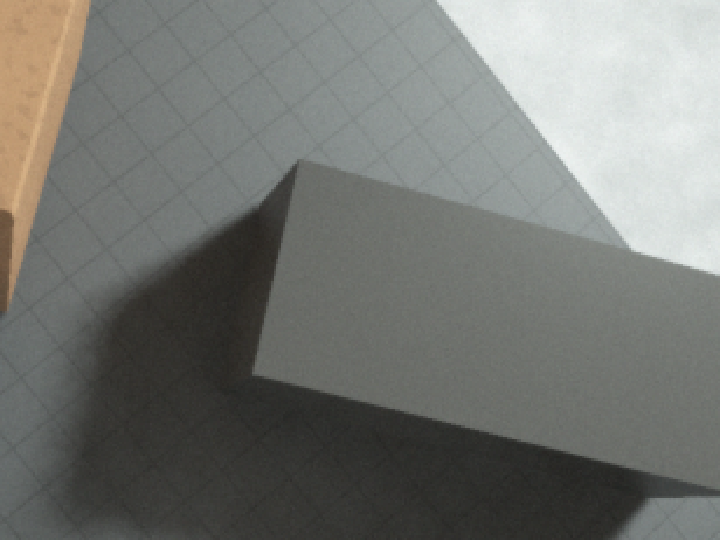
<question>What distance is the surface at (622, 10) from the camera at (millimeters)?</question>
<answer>The depth is 1272 millimetres.</answer>
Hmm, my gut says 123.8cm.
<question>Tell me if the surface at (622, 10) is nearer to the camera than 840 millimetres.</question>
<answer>no</answer>
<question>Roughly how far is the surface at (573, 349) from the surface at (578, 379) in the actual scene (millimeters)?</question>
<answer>It's about 7 millimetres.</answer>
